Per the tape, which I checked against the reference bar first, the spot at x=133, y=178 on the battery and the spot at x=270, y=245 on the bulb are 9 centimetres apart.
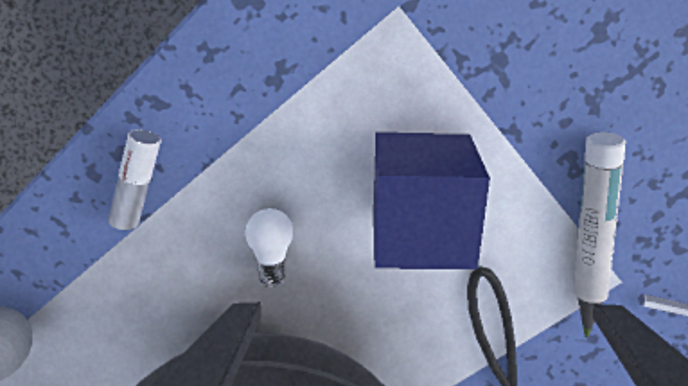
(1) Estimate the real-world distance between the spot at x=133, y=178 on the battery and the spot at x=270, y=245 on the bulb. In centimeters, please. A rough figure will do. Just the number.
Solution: 9
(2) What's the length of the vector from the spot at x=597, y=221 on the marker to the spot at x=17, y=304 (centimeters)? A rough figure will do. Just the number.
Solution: 40
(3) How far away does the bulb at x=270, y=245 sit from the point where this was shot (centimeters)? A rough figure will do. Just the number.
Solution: 34
